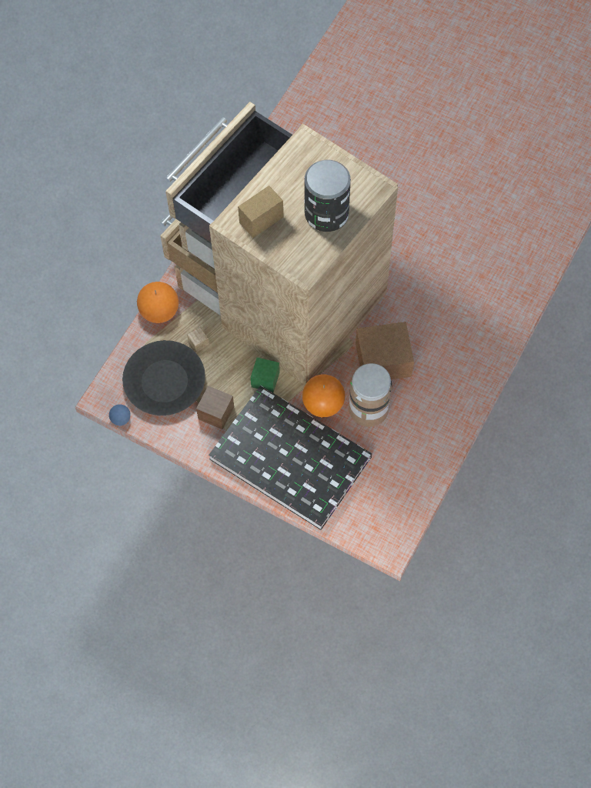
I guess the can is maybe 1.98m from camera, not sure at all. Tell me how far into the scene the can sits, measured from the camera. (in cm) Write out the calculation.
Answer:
True size ~ 12.2 cm
Edge pixels: (327, 159), (327, 231)
Apparent size = 231 - 159 = 72 px
Focal length ~ 1370 px
Distance from the camera = focal length * true size / apparent size = 1370 * 12.2 / 72 = 232.1 cm
